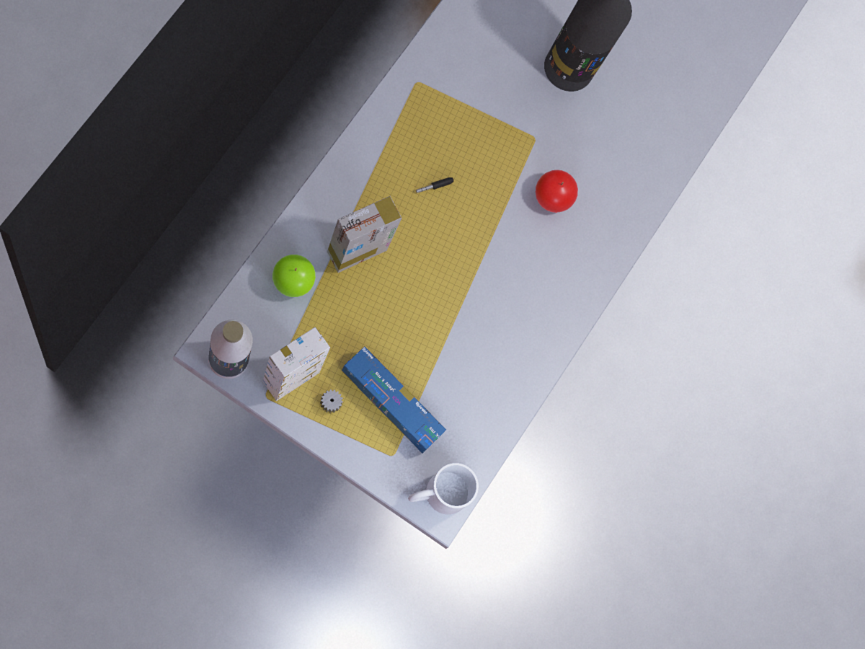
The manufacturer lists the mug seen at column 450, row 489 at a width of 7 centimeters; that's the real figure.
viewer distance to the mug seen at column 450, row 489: 205 centimeters
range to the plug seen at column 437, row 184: 214 centimeters
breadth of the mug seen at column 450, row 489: 7 centimeters
